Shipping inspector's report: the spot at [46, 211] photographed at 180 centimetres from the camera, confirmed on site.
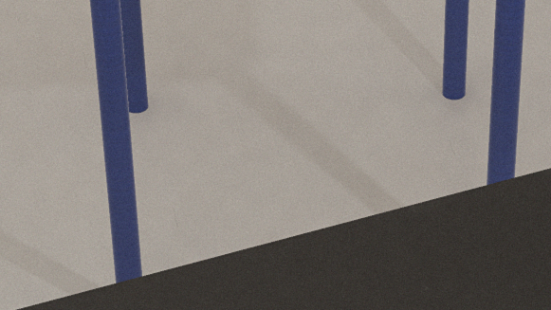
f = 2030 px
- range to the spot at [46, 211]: 180 centimetres
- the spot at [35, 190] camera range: 182.6 centimetres
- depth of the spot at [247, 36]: 202 centimetres
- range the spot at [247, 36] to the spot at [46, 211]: 32.7 centimetres
